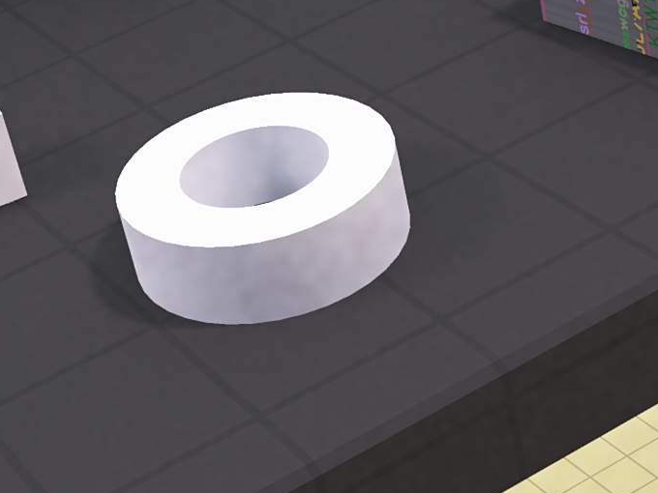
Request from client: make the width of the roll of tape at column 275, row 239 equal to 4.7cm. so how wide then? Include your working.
Distance from the camera ≈ 41.3 cm
Opposite edges: (128, 242), (400, 174)
Apparent size = √((400 - 128)² + (242 - 174)²) = 280 px
Focal length ≈ 2030 px
True size = distance from the camera × apparent size / focal length = 41.3 × 280 / 2030 = 5.7 cm
